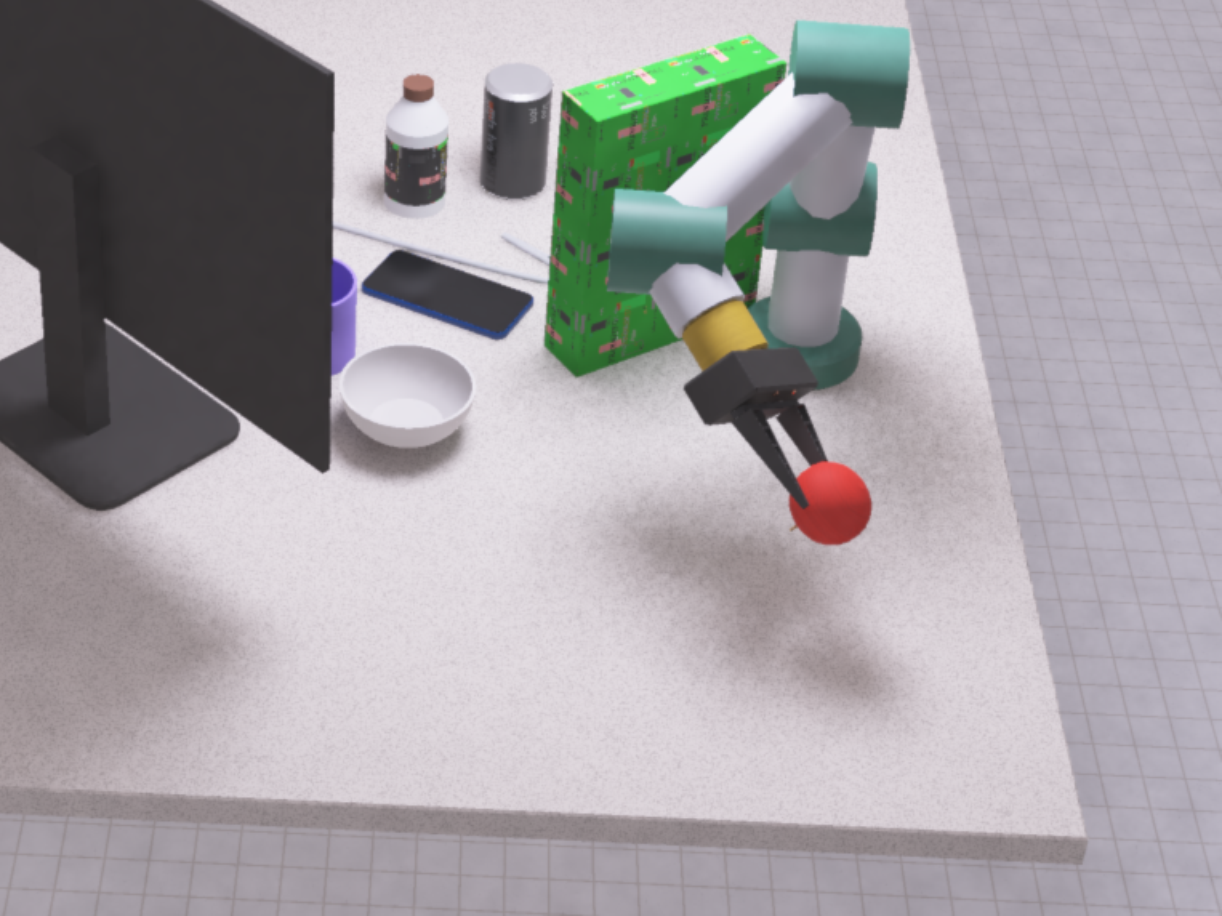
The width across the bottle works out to 0.06 metres.
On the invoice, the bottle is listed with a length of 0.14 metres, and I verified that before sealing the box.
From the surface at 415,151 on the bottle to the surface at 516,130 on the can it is 0.1 metres.
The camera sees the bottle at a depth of 2.47 metres.
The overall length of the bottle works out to 0.14 metres.
